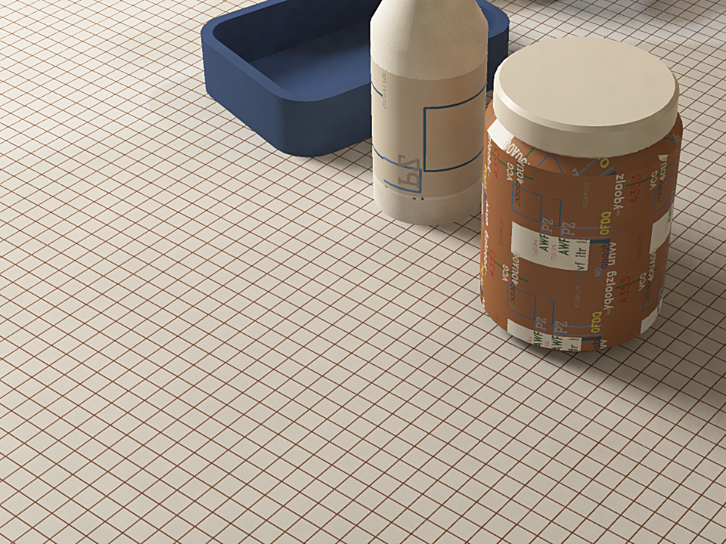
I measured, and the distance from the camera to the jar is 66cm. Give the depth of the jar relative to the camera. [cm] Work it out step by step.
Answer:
Depth = 66.0 cm (as stated)
Answer: 66.0 cm
